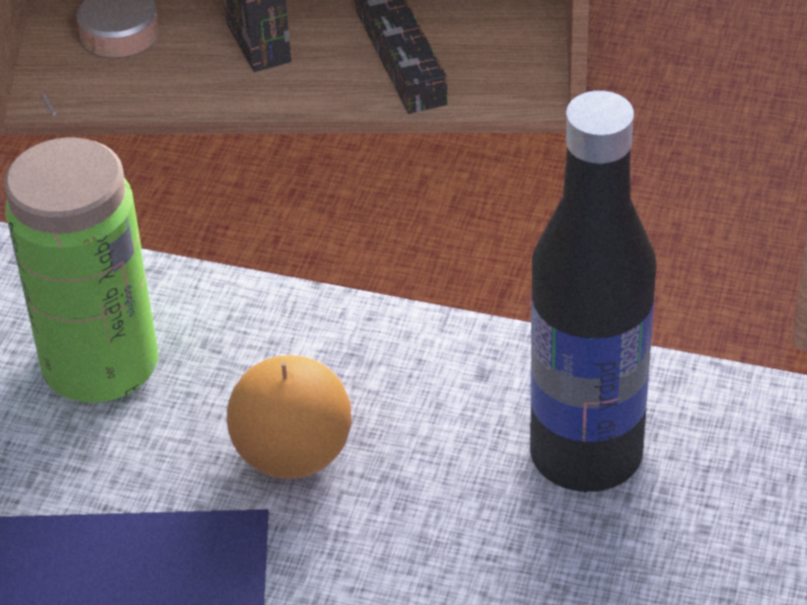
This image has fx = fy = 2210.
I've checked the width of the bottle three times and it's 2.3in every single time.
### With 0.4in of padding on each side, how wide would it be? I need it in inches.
3.1in

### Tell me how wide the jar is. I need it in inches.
2.4in

